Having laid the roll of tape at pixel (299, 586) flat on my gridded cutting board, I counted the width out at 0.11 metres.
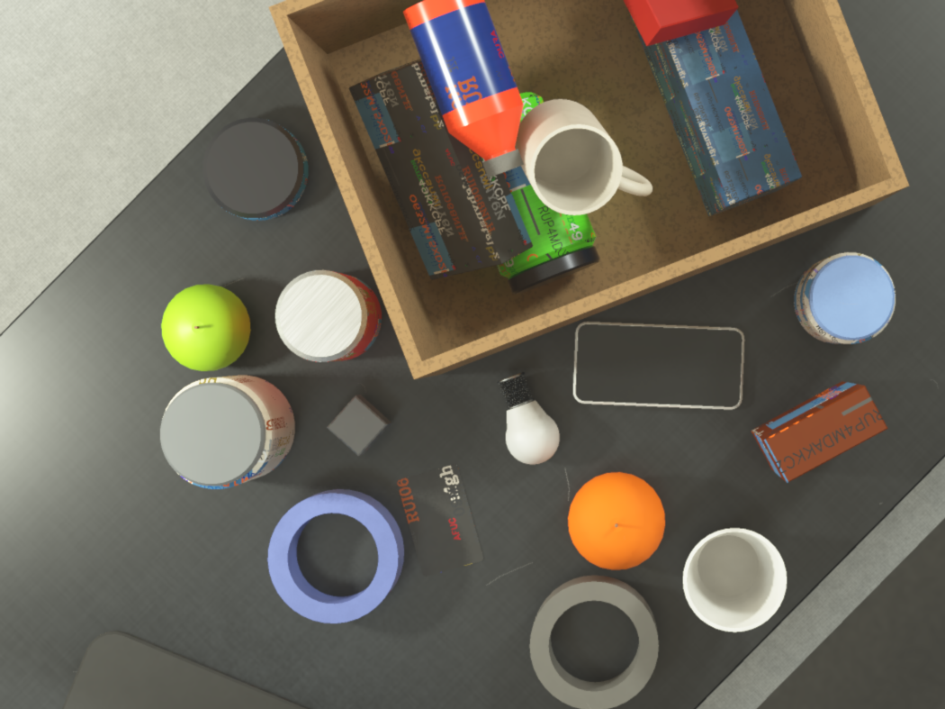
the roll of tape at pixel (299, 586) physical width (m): 0.11
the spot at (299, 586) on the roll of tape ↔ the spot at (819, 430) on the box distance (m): 0.45
